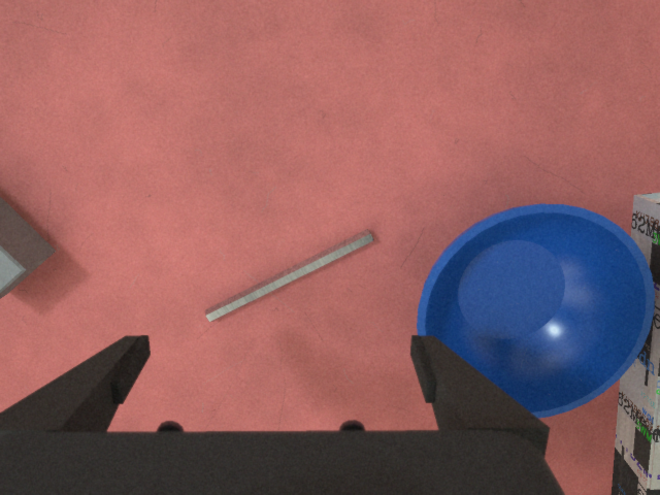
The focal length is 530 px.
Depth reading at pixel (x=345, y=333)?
224 mm.
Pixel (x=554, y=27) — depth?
188 mm.
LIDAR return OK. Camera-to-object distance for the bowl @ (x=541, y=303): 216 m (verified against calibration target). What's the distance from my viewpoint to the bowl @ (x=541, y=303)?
216 m can't be right. It looks like about 216 mm.
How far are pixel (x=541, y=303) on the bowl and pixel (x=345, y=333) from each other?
81 mm.
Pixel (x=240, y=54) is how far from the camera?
190 mm.
